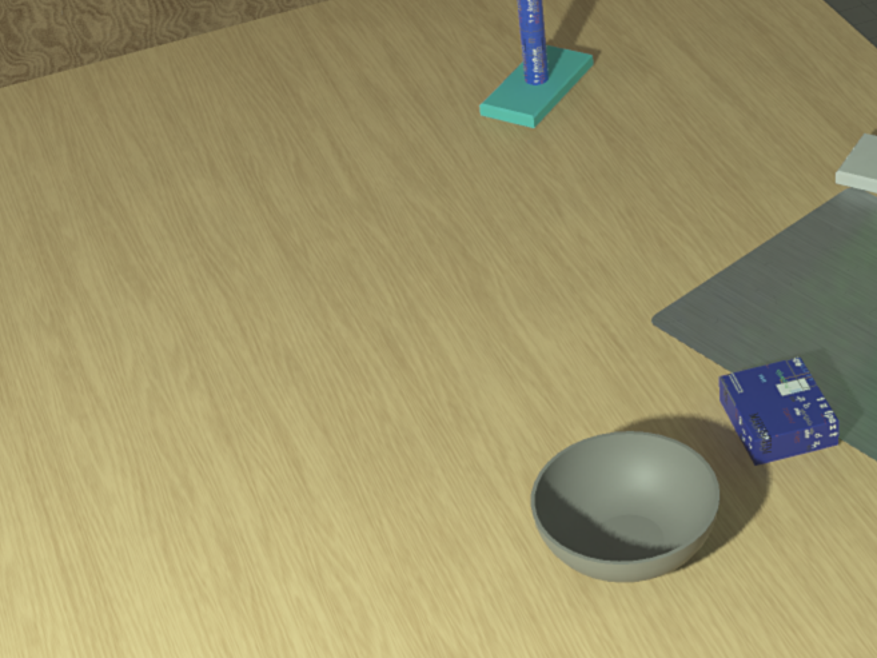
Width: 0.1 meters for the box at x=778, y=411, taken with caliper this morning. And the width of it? That's given as 0.1 meters.
